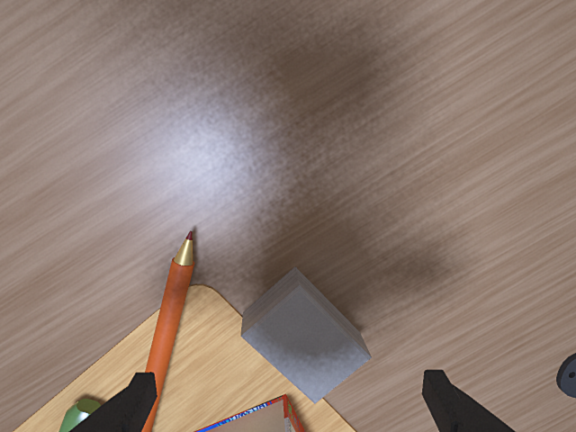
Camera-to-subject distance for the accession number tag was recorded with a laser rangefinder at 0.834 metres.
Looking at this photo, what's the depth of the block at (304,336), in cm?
~16.9 centimeters
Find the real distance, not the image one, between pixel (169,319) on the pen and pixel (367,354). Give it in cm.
~9.3 centimeters
